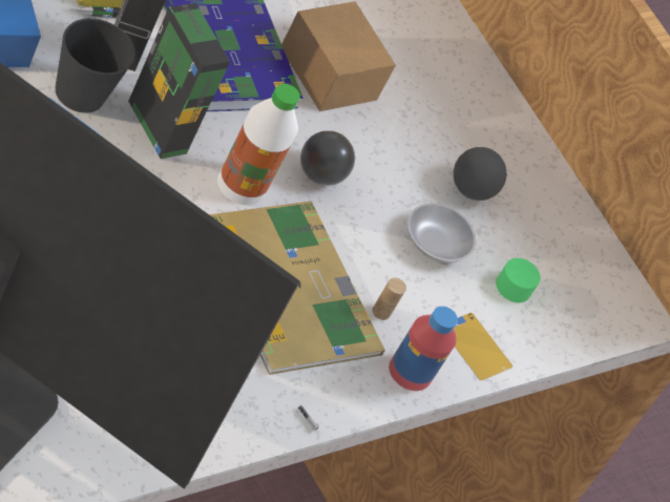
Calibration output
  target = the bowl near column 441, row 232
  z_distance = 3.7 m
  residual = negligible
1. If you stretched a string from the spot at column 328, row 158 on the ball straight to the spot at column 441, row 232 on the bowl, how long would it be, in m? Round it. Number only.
0.2
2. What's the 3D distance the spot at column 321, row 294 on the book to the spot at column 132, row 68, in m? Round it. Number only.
0.5
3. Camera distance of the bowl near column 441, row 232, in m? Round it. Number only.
3.7
